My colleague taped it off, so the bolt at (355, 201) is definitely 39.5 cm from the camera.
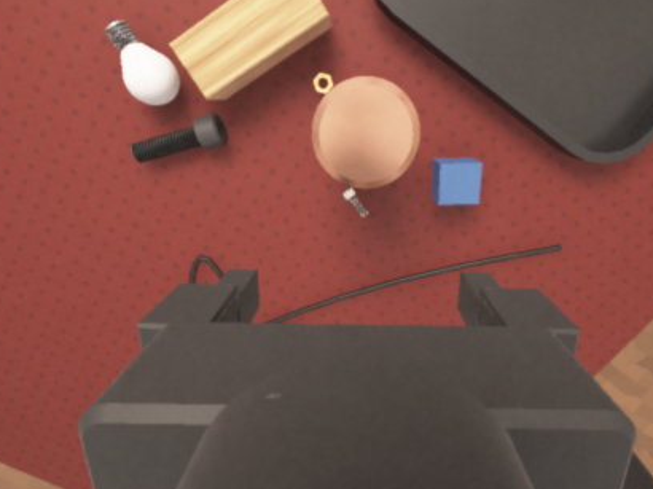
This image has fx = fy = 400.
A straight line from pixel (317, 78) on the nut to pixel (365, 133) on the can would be 16.1 cm long.
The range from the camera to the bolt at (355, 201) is 39.5 cm.
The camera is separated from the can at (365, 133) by 22.6 cm.
